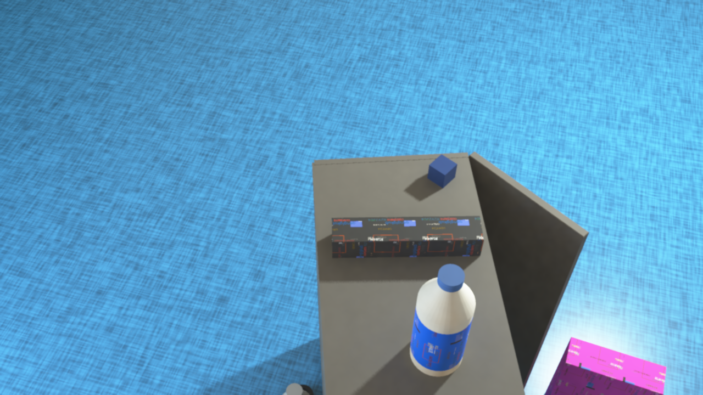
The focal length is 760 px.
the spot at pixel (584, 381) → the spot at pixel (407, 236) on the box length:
0.542 metres
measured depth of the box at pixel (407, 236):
1.07 metres
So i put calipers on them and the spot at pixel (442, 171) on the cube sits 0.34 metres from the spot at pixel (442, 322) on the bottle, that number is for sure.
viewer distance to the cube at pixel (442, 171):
1.164 metres
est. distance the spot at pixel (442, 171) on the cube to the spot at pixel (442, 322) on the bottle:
0.34 metres
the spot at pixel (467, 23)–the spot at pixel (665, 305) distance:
1.075 metres
